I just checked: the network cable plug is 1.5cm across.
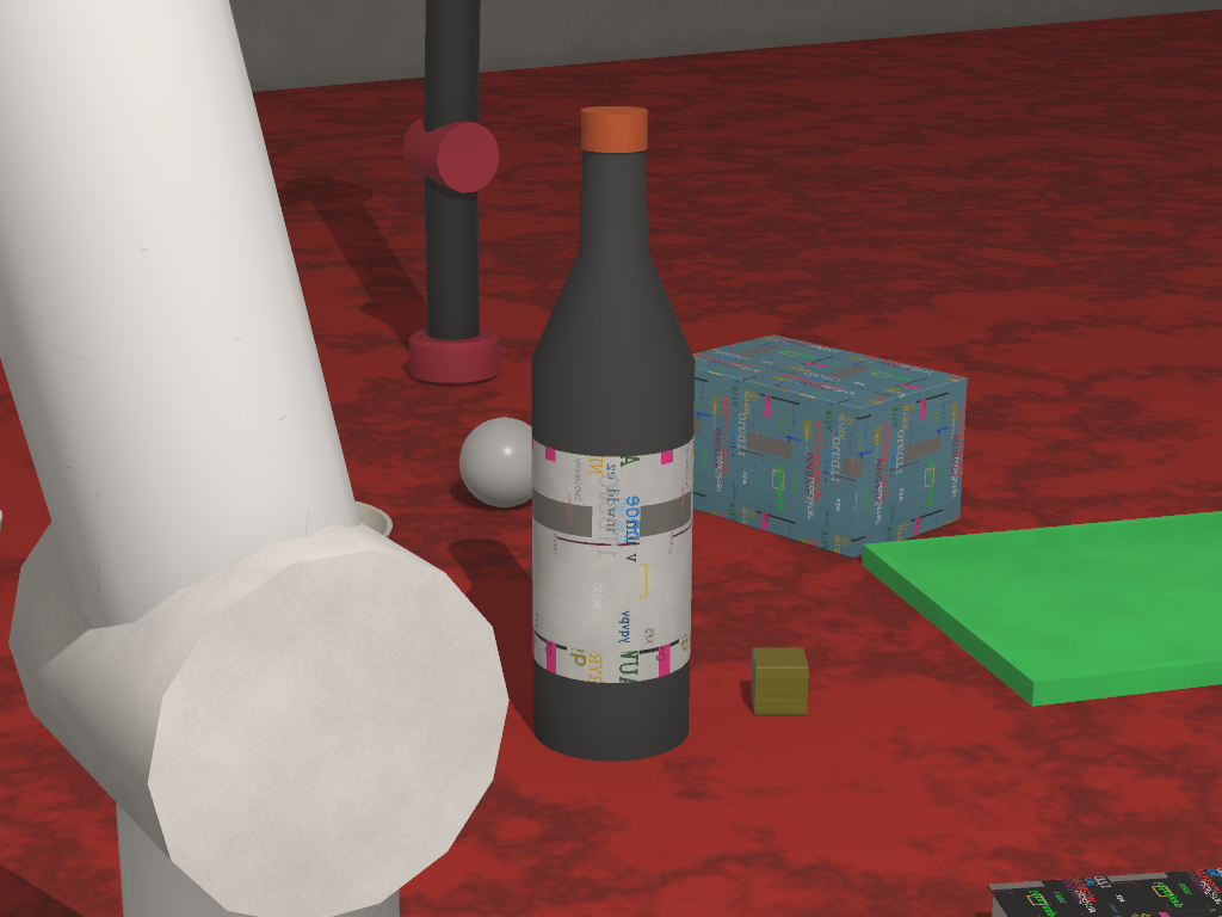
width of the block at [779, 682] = 2.7cm.
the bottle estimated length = 30.5cm.
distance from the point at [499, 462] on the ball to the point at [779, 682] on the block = 34.9cm.
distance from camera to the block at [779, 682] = 104.8cm.
